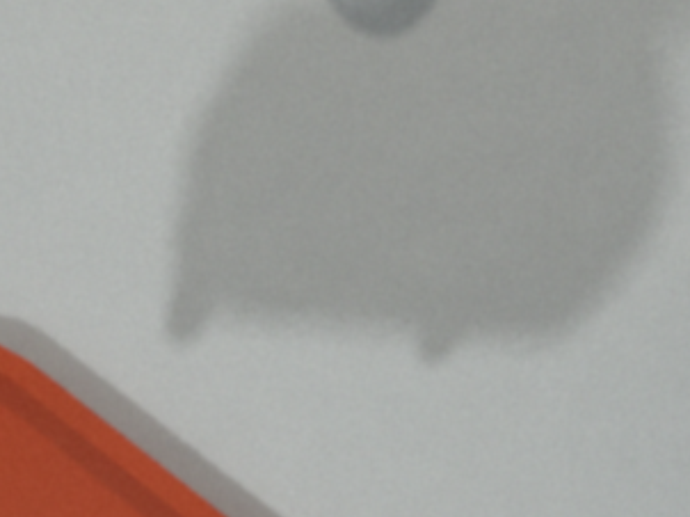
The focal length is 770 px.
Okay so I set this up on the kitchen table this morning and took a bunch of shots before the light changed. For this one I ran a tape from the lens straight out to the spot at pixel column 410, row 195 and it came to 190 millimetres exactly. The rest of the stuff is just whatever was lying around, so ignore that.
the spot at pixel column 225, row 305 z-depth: 177 millimetres
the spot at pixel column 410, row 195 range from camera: 190 millimetres
